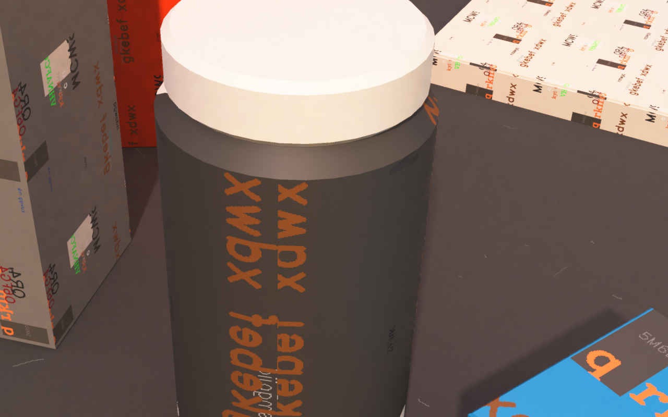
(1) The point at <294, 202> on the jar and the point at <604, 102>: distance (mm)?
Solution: roughly 273mm
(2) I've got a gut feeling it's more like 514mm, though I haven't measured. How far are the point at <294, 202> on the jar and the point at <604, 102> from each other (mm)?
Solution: roughly 273mm
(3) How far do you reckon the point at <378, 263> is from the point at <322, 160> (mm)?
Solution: roughly 32mm
